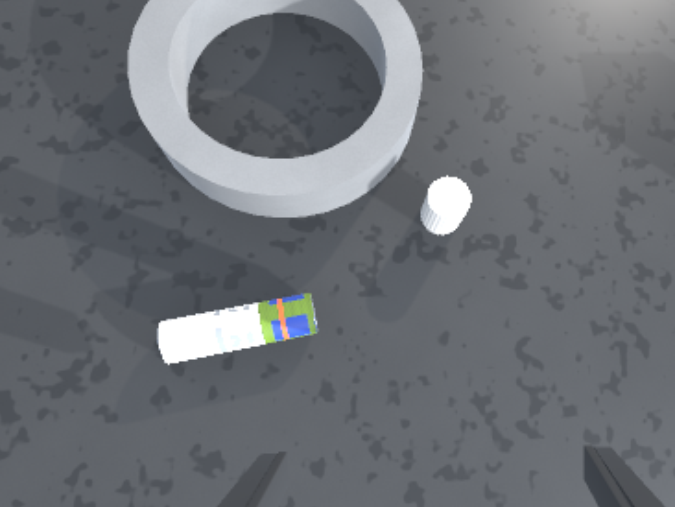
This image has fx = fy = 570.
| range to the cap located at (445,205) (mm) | 199 |
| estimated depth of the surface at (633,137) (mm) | 227 |
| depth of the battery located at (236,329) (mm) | 196 |
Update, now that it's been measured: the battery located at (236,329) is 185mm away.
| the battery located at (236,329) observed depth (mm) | 185 |
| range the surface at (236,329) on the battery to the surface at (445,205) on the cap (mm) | 77 |
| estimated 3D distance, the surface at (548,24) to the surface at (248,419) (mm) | 191 |
